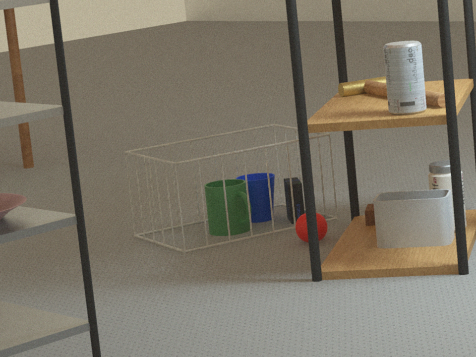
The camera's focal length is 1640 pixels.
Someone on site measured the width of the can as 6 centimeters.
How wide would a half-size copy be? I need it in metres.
0.03 m
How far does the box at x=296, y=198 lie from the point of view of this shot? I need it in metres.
3.11 m
